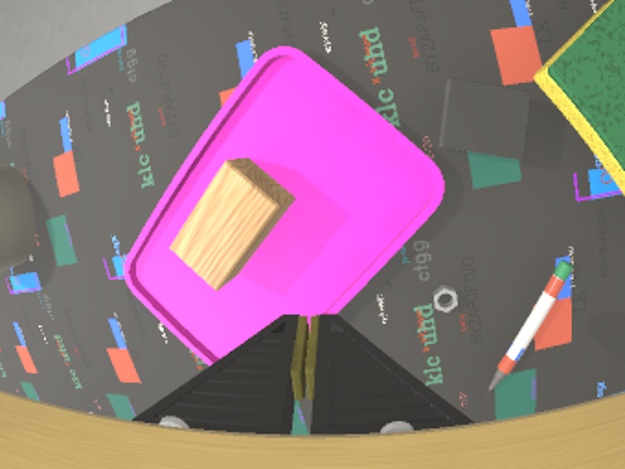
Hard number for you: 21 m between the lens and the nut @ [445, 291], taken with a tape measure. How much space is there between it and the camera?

It looks closer to 20.8 cm, so I'd double-check that 21 m.

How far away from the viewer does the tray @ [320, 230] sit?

That's 22.1 cm.

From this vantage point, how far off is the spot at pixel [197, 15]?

Maybe 21.3 cm.

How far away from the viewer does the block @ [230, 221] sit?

I'd estimate 19.8 cm.

